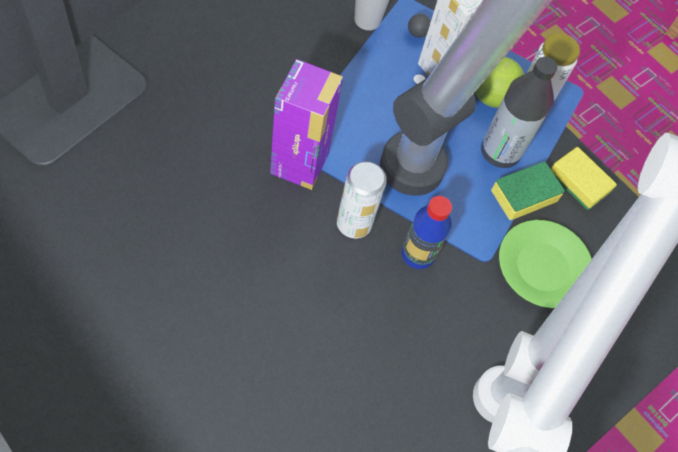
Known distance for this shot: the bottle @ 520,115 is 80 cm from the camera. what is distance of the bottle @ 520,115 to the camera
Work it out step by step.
Depth = 80.0 cm (from the question)
There's nothing to calculate: the depth is 80.0 cm.
